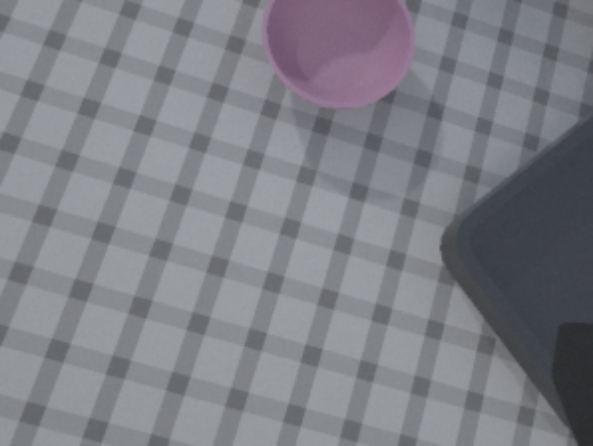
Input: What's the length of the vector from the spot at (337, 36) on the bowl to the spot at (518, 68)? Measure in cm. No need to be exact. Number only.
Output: 12
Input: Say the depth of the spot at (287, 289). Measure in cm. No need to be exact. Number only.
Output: 33
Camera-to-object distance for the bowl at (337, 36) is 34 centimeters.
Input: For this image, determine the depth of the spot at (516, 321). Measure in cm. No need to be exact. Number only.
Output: 30
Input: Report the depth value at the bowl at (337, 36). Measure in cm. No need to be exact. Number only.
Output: 34
